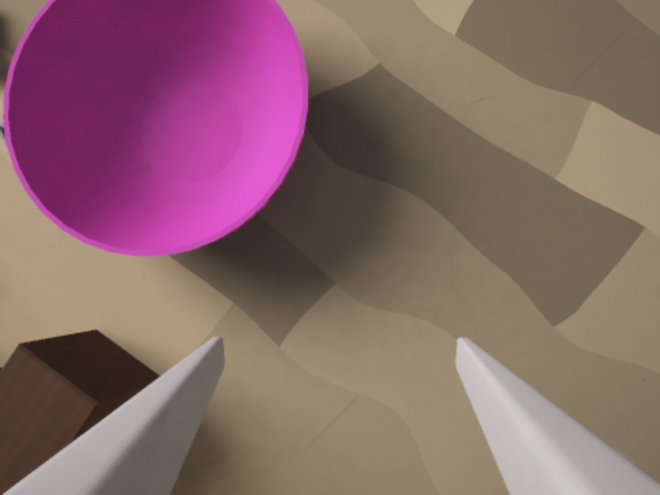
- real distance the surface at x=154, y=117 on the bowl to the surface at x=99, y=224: 8 centimetres
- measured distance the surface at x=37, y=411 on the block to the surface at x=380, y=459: 18 centimetres
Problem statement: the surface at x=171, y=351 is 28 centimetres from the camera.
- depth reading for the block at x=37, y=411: 22 centimetres
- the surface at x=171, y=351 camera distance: 28 centimetres
